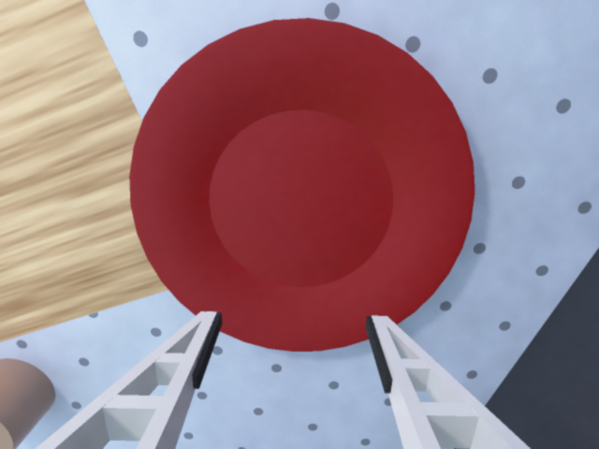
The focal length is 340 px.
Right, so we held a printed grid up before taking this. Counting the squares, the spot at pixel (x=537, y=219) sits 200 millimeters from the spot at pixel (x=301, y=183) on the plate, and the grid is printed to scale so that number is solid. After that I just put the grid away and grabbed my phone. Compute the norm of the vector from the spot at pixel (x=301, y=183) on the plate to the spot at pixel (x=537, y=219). 200 millimeters.
